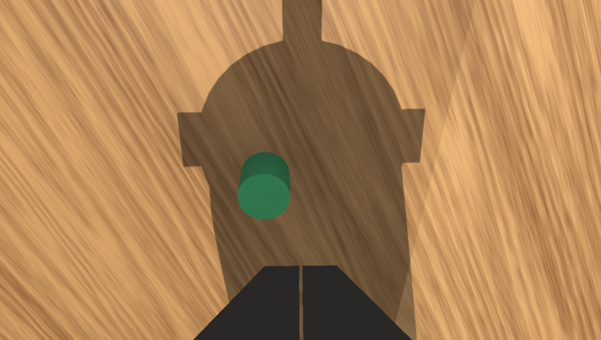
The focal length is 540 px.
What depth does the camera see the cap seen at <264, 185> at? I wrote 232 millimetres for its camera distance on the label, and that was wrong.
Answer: Around 230 millimetres.
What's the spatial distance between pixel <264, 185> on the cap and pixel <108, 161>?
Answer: It's about 76 millimetres.
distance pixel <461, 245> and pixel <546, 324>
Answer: Approximately 77 millimetres.
